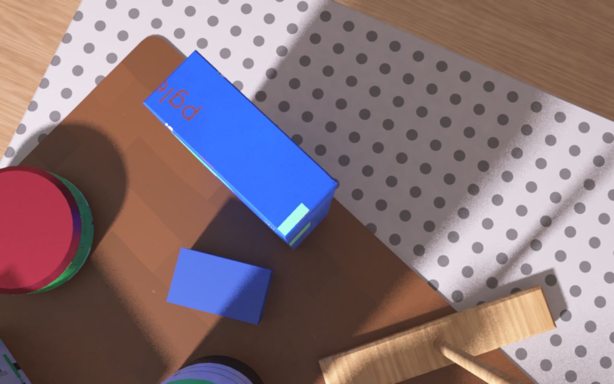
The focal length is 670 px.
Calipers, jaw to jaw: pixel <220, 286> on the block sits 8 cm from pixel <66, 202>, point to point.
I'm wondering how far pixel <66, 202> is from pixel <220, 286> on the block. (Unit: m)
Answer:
0.08 m
